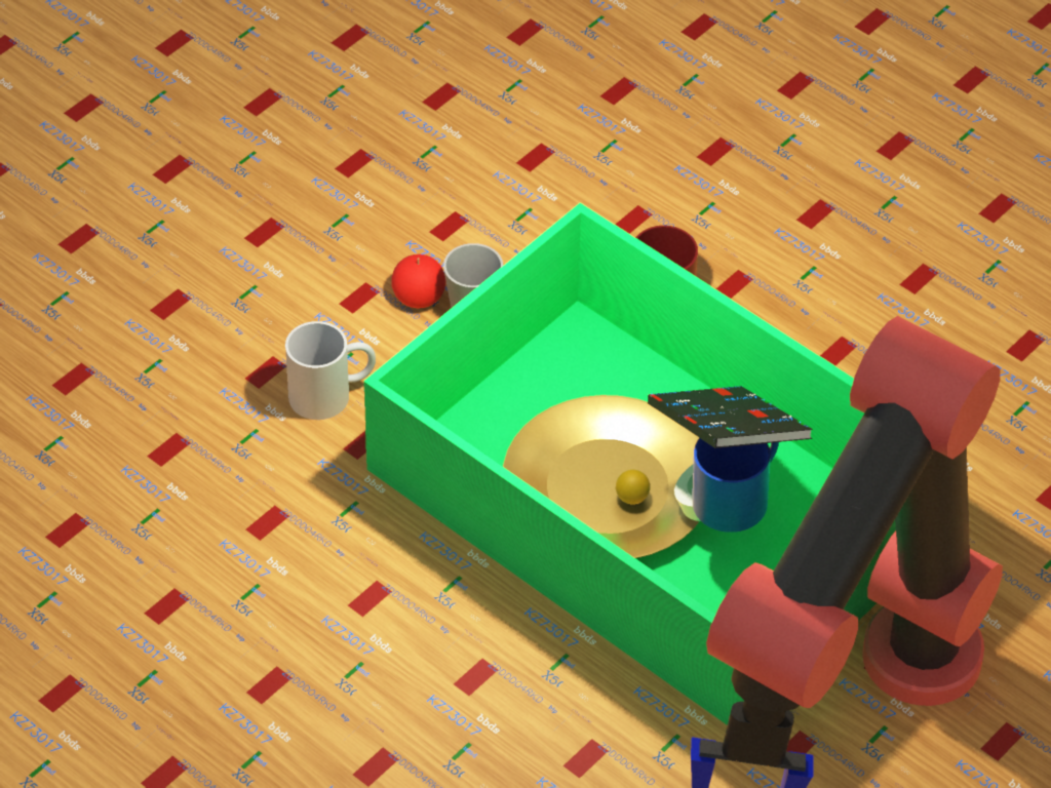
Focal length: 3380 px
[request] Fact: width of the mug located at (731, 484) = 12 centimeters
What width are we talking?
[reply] 12 centimeters, as you mentioned.
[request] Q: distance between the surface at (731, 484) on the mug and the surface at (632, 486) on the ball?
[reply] Straight line: 28 centimeters.
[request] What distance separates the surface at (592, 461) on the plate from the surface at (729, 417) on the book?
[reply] 36 centimeters
